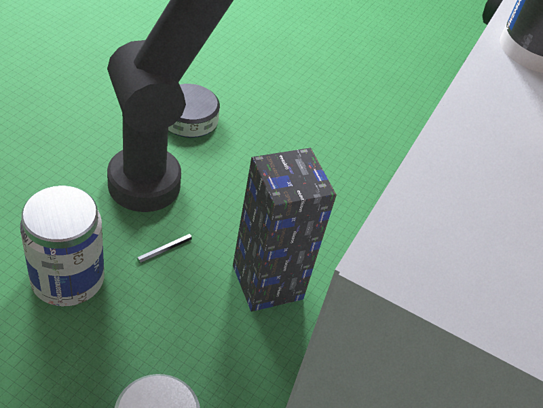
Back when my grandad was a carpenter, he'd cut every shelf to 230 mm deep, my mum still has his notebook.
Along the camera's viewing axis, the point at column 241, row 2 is 1254 mm out.
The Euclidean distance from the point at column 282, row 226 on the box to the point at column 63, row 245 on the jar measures 222 mm.
